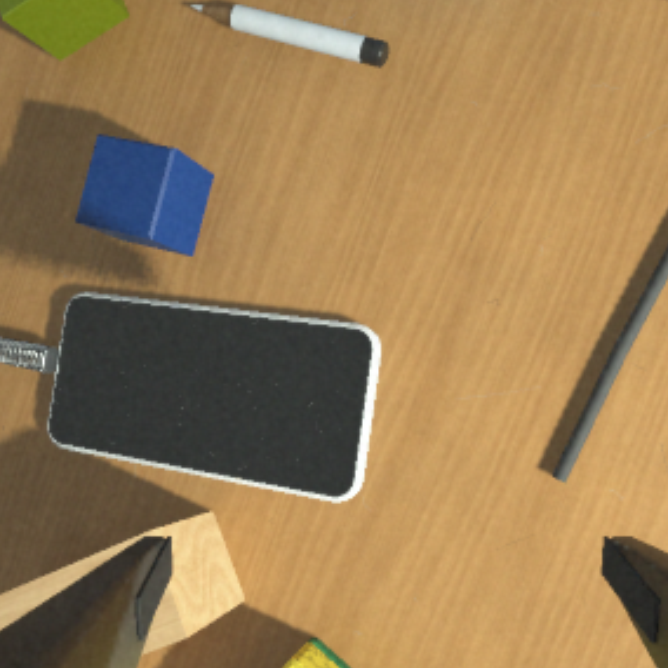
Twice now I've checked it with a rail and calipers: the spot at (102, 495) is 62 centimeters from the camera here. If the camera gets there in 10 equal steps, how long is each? That would be 6.2 centimeters.
